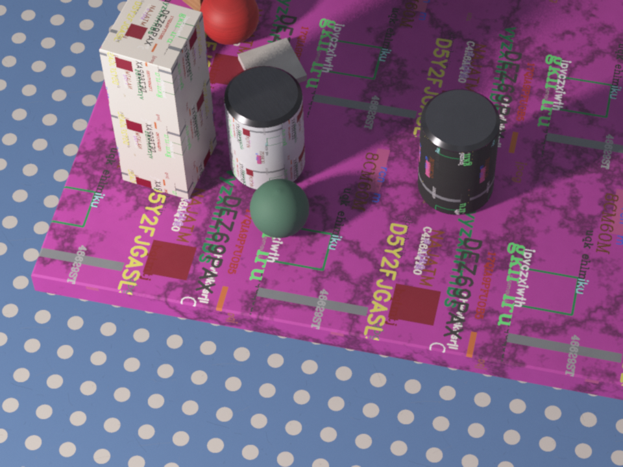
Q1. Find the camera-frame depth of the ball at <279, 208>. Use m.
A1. 1.7m

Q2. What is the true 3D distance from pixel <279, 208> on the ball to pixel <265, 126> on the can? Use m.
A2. 0.08m

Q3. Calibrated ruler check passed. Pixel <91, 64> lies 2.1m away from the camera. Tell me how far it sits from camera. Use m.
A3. 2.1m

